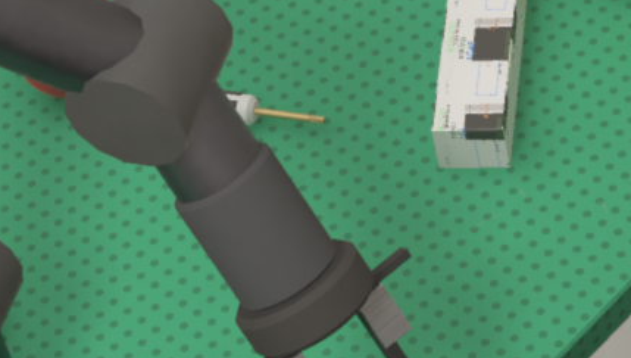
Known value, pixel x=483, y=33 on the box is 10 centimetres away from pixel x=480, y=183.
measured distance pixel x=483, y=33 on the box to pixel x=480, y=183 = 10 centimetres
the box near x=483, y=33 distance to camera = 230 centimetres
